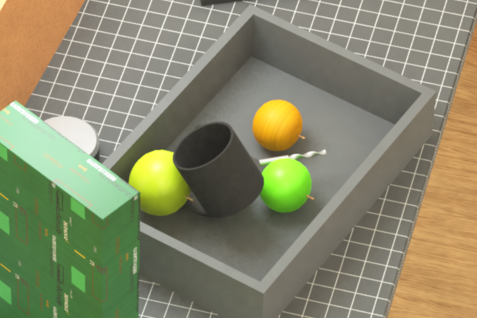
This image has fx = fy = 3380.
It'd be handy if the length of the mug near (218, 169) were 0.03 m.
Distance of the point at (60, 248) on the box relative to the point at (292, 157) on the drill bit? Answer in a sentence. As the crow flies, the point at (292, 157) on the drill bit to the point at (60, 248) on the box is 0.42 m.
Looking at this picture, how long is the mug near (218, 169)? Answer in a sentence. The overall length of the mug near (218, 169) works out to 0.11 m.
